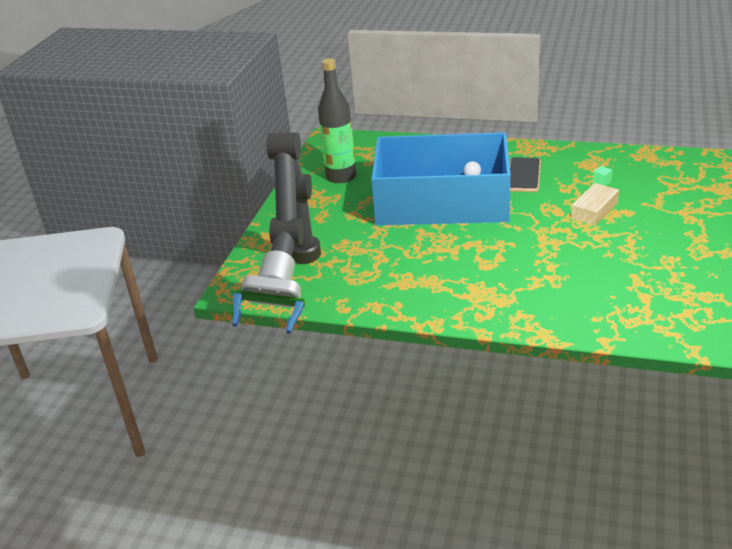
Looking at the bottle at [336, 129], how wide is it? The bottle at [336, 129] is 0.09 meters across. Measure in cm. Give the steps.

Physical span = 9.0 cm (as stated)
No estimate is needed, so the answer is 9.0 cm.
